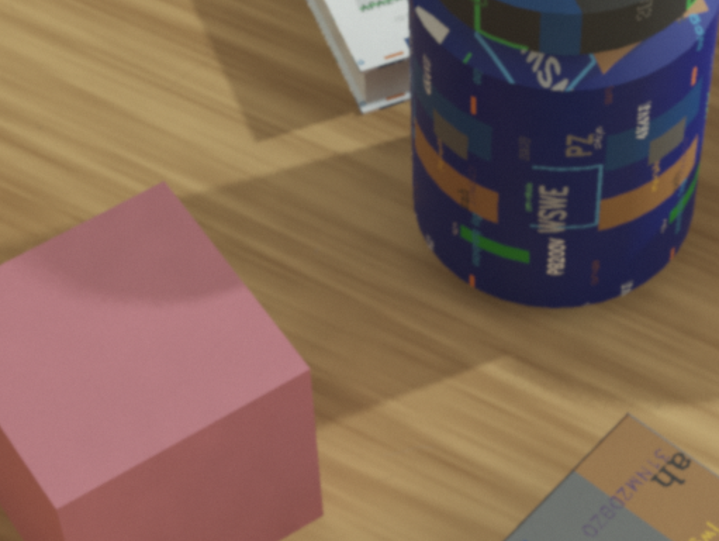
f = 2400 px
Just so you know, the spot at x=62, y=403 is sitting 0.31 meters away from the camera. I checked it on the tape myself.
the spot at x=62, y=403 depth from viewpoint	0.31 meters
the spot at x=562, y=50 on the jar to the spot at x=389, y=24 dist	0.074 meters
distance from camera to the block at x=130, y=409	0.309 meters
